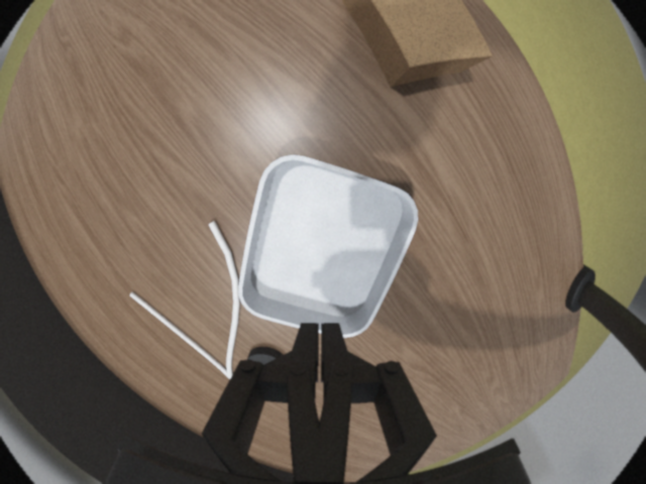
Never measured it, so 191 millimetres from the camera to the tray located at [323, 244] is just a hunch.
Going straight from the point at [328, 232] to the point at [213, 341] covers 205 millimetres.
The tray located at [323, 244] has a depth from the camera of 210 millimetres.
